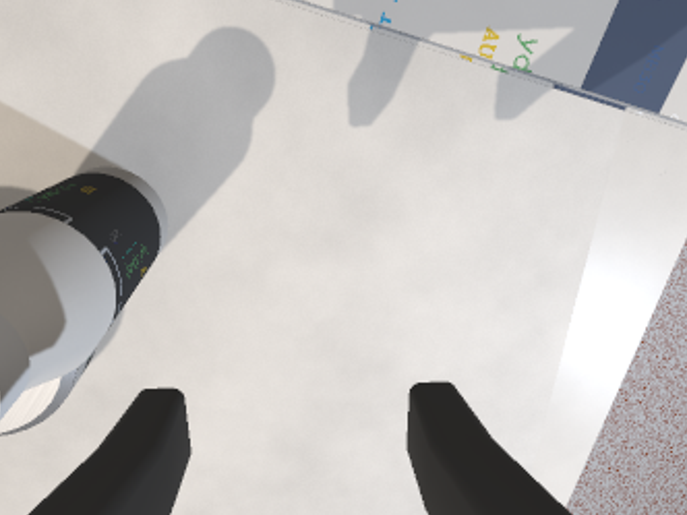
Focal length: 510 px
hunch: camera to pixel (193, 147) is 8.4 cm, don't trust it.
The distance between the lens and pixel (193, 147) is 20.3 cm.
